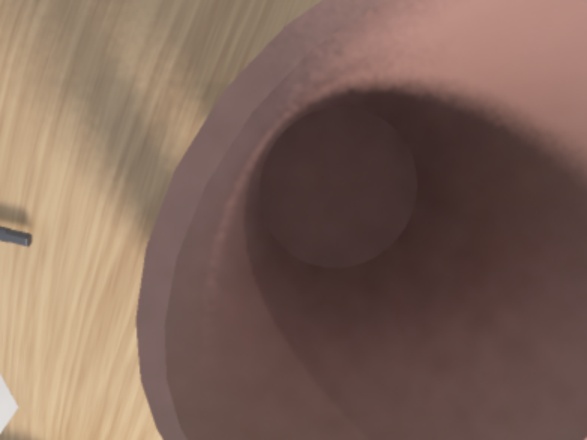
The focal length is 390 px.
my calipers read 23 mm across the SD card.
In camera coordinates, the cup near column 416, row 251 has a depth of 131 mm.
